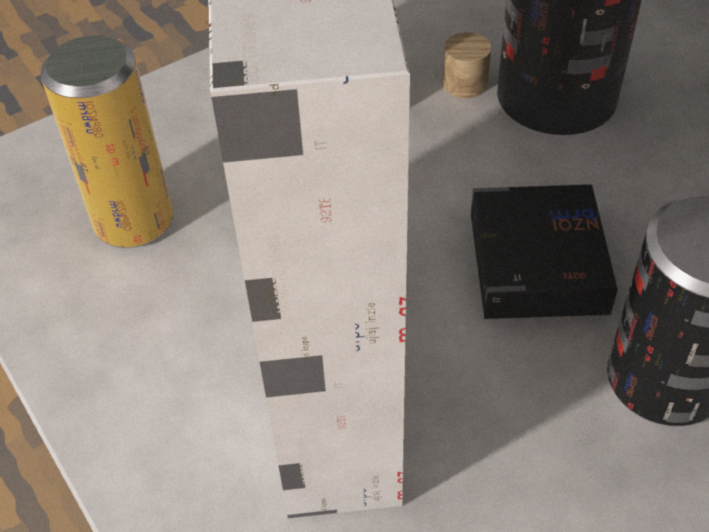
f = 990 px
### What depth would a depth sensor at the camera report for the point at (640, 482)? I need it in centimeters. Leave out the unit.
52.4

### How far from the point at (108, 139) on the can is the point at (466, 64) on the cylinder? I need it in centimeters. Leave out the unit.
26.9

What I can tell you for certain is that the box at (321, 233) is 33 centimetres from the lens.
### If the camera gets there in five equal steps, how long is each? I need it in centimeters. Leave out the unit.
6.6

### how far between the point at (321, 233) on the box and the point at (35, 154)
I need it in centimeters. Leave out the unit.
39.5

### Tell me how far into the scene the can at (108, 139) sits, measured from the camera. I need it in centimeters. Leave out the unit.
53.5

